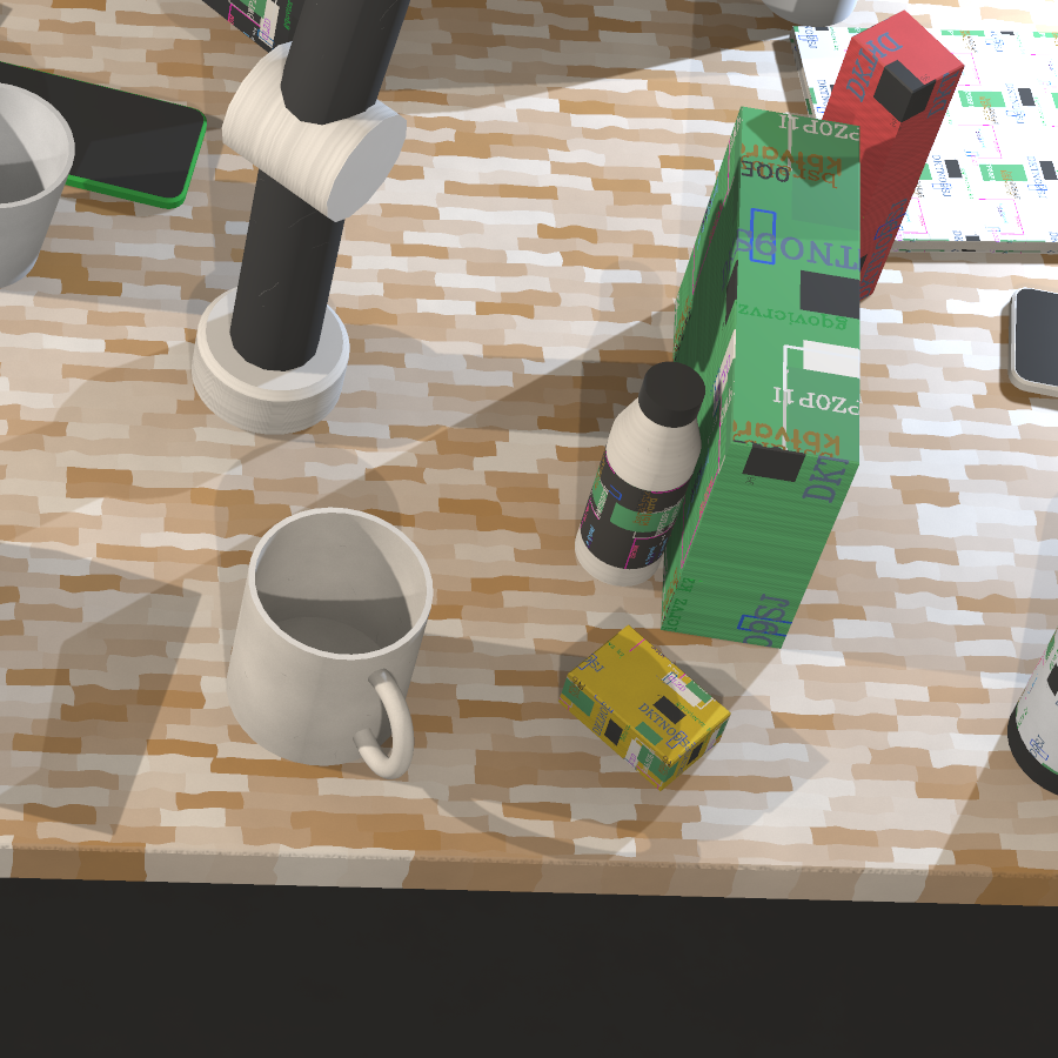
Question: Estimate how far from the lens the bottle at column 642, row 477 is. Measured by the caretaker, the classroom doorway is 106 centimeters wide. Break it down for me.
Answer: Actual size ≈ 4.3 cm
Opposite edges: (602, 459), (687, 487)
Size in pixels = sqrt((687 - 602)^2 + (487 - 459)^2) = 89 px
Focal length ≈ 3470 px
Depth = focal length * actual size / size in pixels = 3470 * 4.3 / 89 = 167.7 cm
